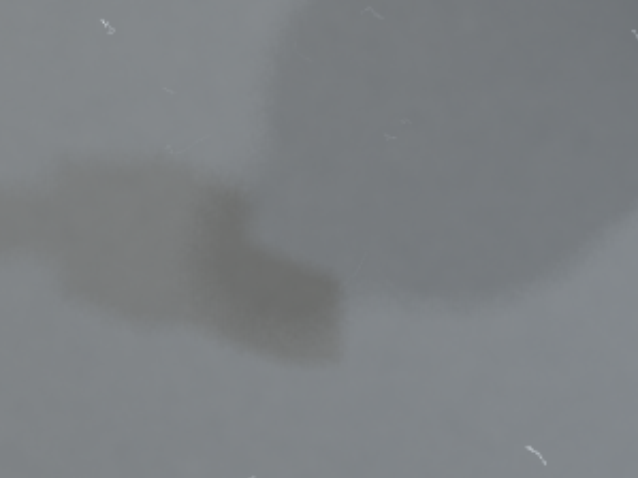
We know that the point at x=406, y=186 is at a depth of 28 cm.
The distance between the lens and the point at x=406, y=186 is 28 cm.
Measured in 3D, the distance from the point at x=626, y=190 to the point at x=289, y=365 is 8.7 cm.
